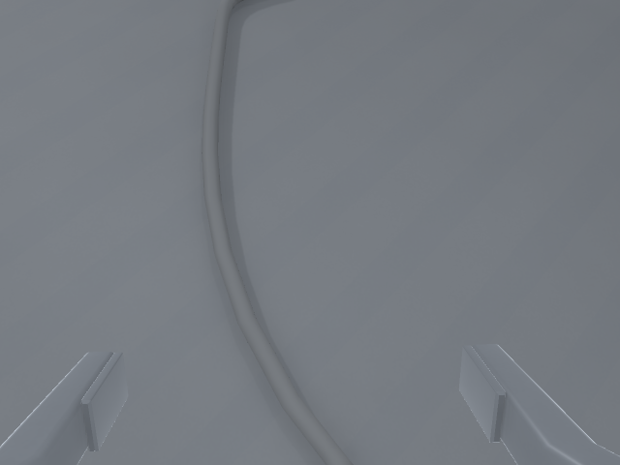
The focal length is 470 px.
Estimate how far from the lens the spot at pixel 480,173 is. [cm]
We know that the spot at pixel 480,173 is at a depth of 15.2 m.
I think there's been a mix-up: it looks like 15.2cm, not 15.2 m.

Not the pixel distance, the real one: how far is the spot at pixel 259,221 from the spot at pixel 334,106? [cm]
5.2cm

